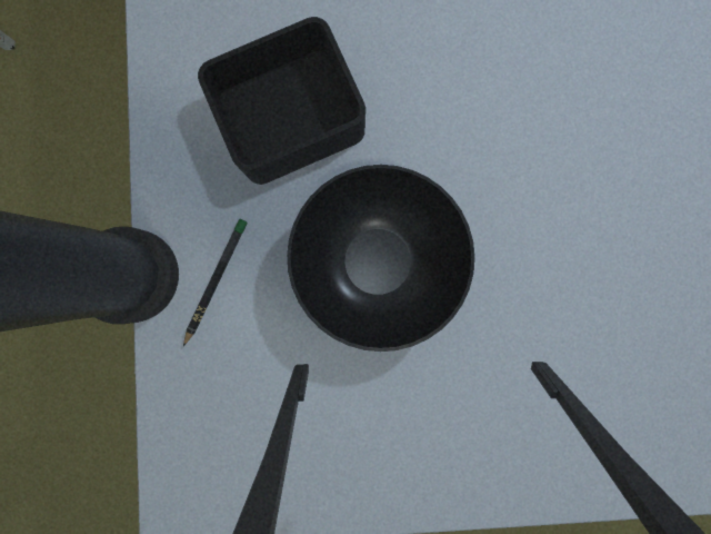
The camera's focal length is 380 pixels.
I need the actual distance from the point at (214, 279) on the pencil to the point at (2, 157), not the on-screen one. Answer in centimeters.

Approximately 146.6 cm.

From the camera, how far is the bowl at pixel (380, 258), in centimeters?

36.4 cm from the camera.

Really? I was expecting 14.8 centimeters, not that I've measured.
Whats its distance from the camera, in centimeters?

Roughly 36.4 cm from the viewpoint.

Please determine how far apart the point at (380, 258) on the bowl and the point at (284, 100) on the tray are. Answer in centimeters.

I'd say 18.1 cm.

